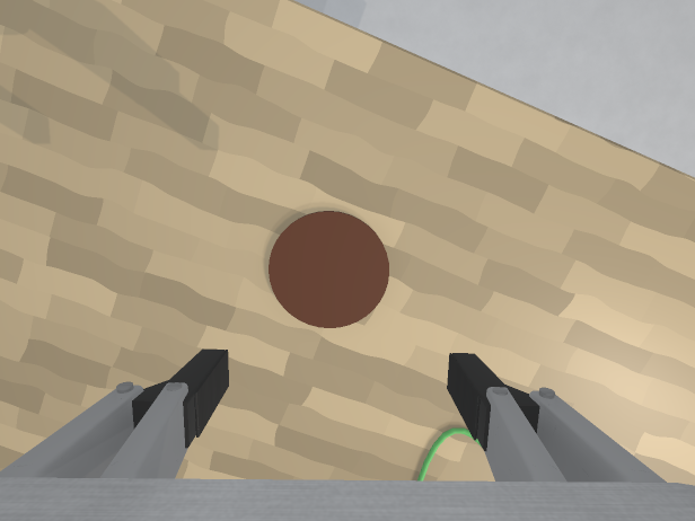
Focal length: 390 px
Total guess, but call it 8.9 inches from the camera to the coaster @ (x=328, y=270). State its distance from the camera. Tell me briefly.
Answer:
Close to 11.4 inches.
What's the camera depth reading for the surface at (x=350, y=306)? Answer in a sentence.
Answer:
It's 11.6 inches away.
